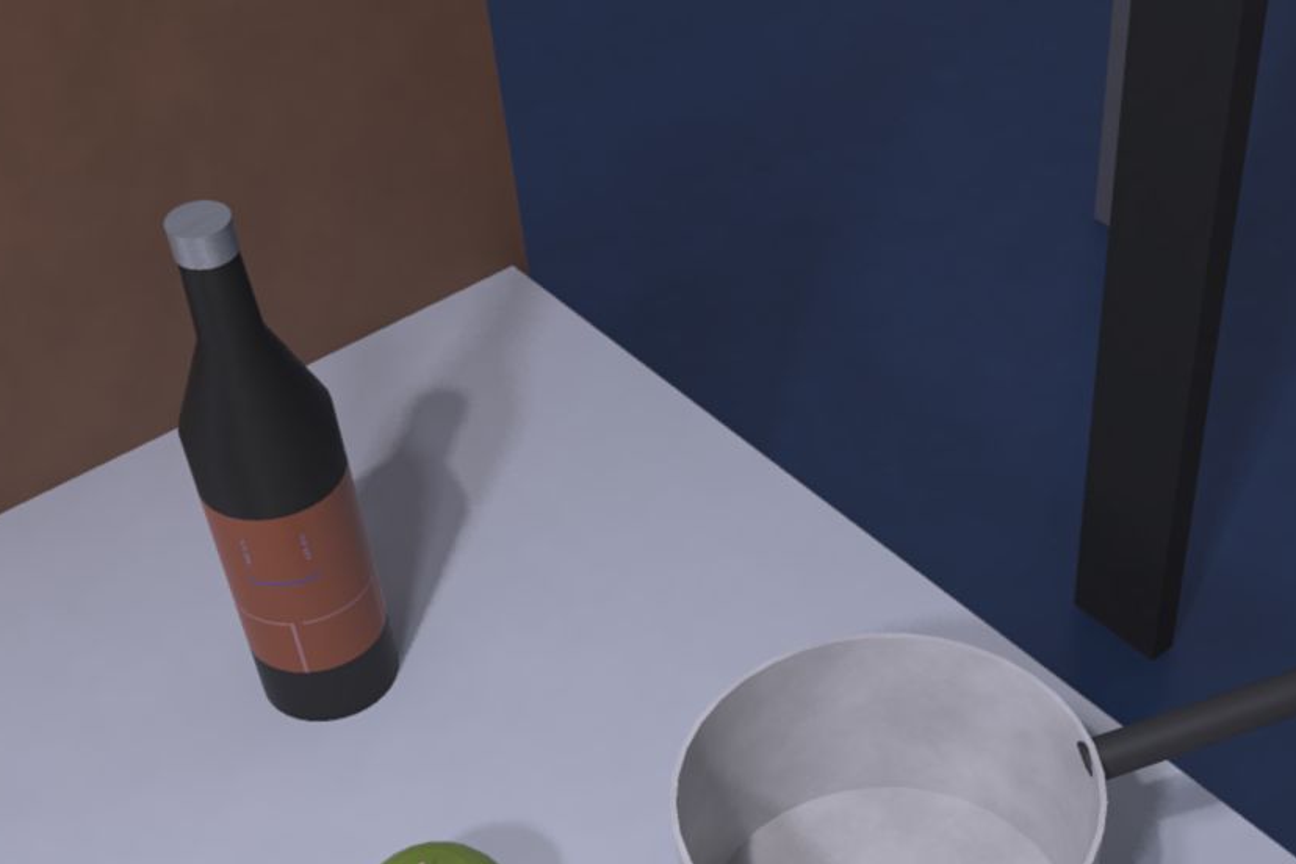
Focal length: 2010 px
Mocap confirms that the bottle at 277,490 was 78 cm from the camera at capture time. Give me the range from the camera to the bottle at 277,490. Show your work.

Distance from the camera ≈ 78.0 cm (given)
No estimate is needed, so the answer is 78.0 cm.
